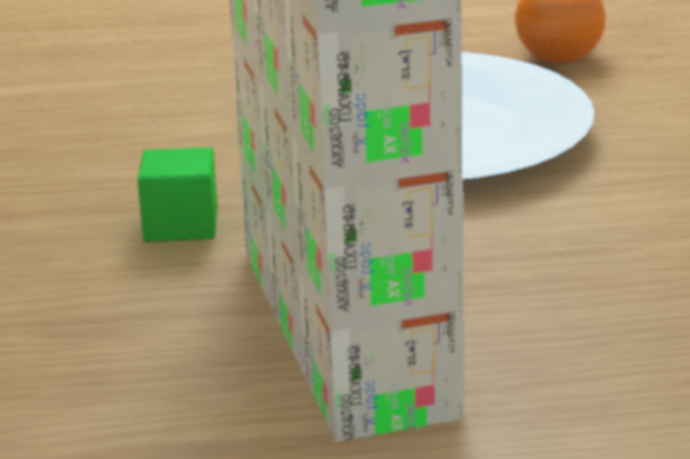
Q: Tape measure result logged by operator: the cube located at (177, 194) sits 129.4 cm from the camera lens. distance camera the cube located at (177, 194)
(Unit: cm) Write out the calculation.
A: Depth = 129.4 cm (from the question)
No estimate is needed, so the answer is 129.4 cm.
